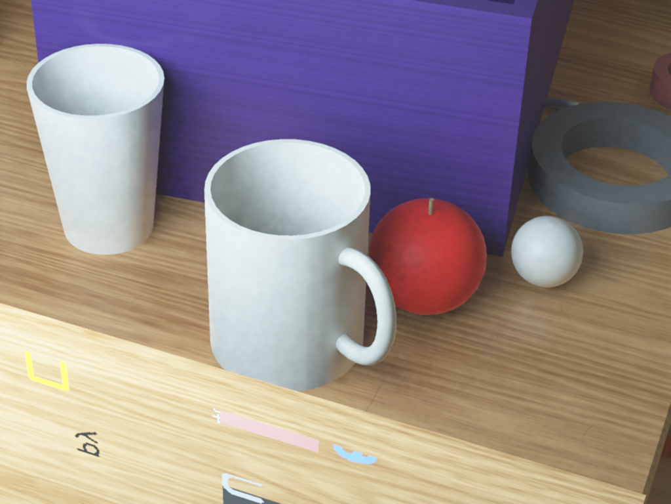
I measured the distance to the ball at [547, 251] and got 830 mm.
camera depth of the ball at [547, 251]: 830 mm
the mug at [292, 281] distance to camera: 740 mm
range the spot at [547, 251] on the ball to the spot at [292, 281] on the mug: 164 mm
